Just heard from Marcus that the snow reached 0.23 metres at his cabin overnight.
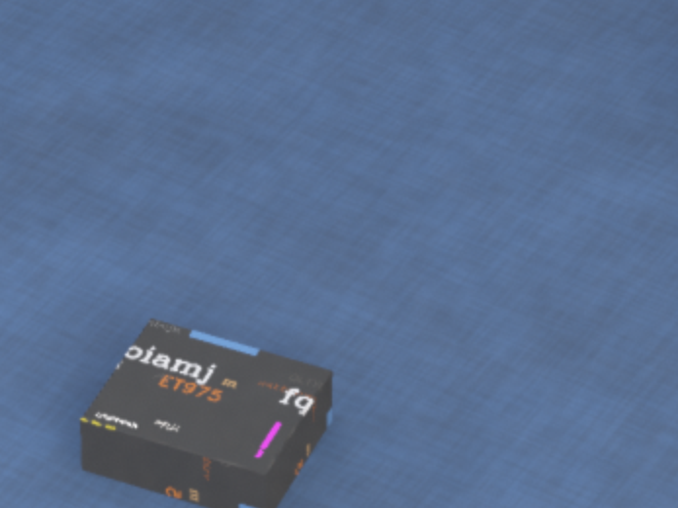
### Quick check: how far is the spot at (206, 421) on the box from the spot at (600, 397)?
The distance is about 0.18 metres.

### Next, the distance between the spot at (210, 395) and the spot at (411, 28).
Straight line: 0.31 metres.

